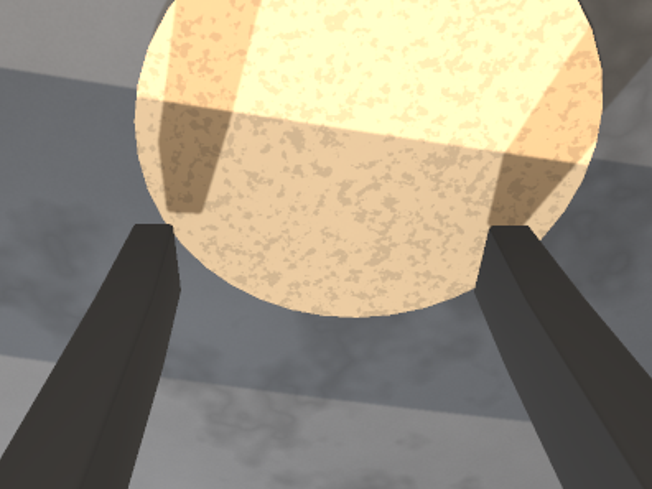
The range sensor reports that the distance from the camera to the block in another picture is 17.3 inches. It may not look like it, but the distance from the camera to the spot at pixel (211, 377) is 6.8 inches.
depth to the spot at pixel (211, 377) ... 6.8 inches.
